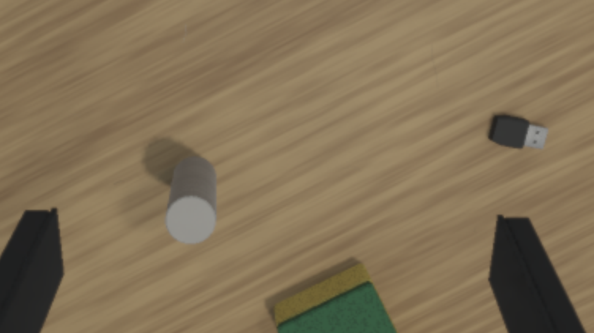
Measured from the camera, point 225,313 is 49.5 centimeters away.
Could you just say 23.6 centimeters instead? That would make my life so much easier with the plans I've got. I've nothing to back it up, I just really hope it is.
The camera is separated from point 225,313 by 49.5 centimeters.
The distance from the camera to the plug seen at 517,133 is 47.2 centimeters.
